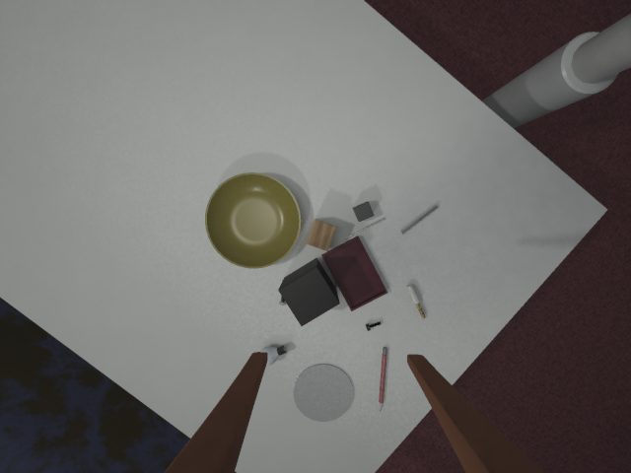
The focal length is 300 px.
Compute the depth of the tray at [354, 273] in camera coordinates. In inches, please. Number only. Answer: 19.3
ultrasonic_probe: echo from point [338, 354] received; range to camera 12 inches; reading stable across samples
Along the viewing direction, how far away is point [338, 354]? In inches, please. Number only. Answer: 12
